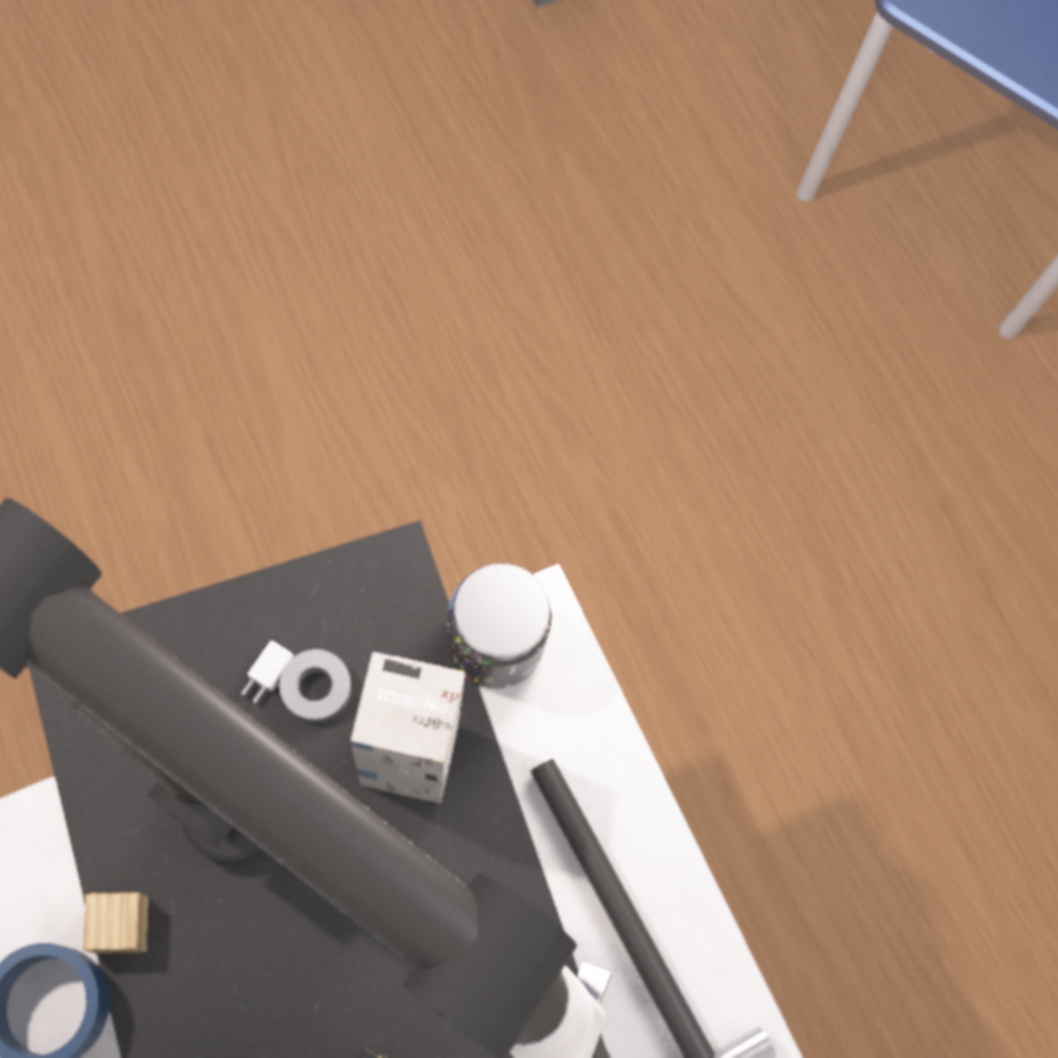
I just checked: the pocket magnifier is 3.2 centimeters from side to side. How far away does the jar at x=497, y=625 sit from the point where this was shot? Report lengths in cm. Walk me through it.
Physical size: about 8.5 cm
Edges: (447, 622), (548, 629)
Size in pixels = sqrt((548 - 447)^2 + (629 - 622)^2) = 101 px
Focal length: about 1420 px
Distance = focal length * physical size / size in pixels = 1420 * 8.5 / 101 = 119.5 cm
